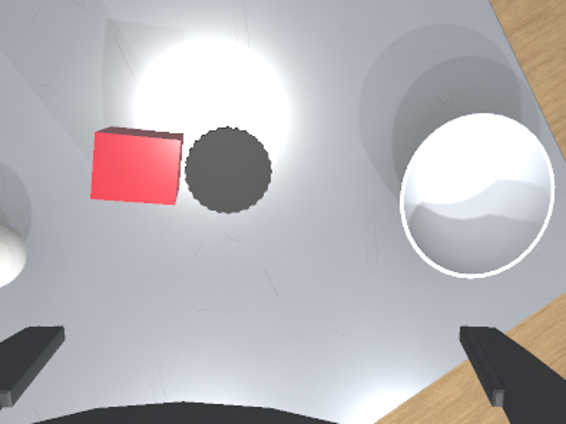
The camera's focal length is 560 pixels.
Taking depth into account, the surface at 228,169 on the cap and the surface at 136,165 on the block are 6.8 cm apart.
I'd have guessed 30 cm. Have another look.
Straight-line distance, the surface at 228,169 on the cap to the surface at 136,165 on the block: 6.8 cm.
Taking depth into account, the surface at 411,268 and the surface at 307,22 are 19.9 cm apart.
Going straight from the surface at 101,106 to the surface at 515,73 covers 29.9 cm.
